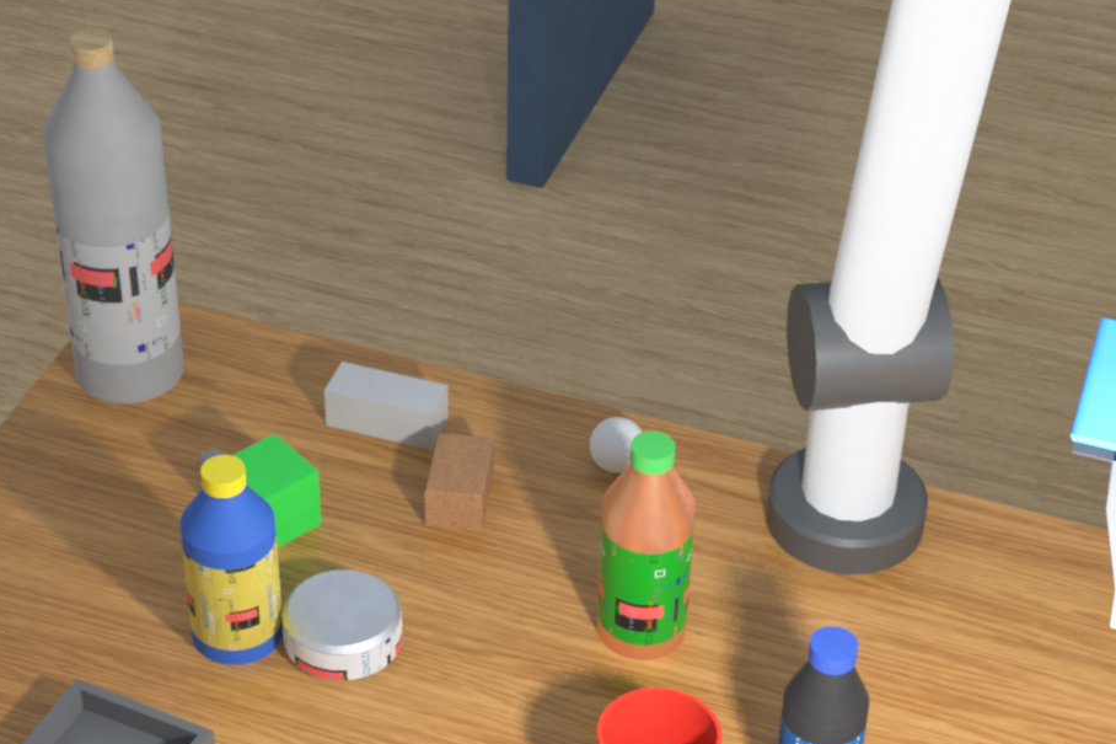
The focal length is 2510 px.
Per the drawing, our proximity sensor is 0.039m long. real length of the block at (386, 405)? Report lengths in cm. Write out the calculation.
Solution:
Distance ≈ 196.0 cm
Endpoints: (324, 390), (448, 419)
Size in the image = √((448 - 324)² + (419 - 390)²) = 127 px
Real size = distance × size in the image / focal length = 196.0 × 127 / 2510 = 9.9 cm
